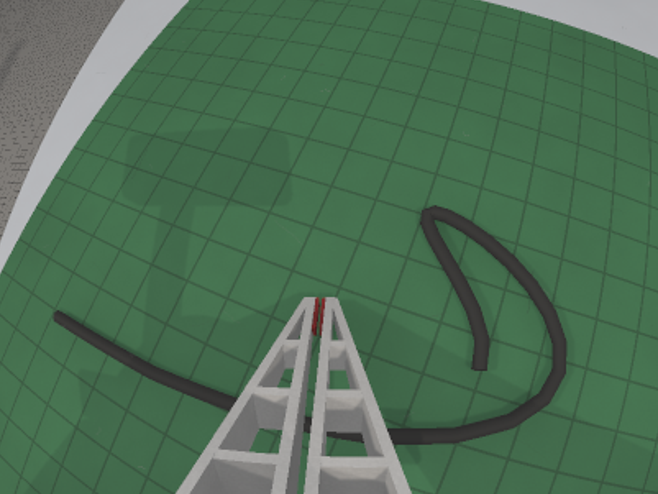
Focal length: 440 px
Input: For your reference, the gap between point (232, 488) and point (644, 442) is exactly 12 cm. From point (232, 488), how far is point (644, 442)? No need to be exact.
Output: 12 cm.
